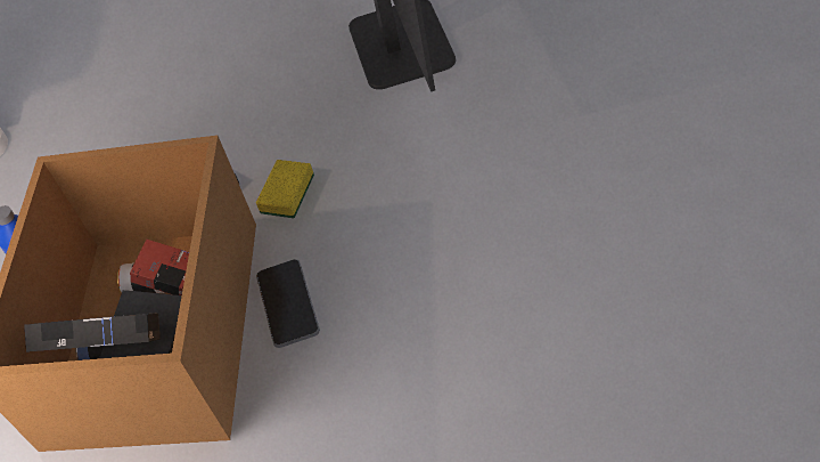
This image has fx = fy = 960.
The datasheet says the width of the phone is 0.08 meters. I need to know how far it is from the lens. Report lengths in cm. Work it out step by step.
True span ≈ 8.0 cm, as given
Endpoints: (264, 310), (310, 296)
Apparent span = sqrt((310 - 264)^2 + (310 - 296)^2) = 48 px
Distance = focal length * true span / apparent span = 960 * 8.0 / 48 = 160.0 cm
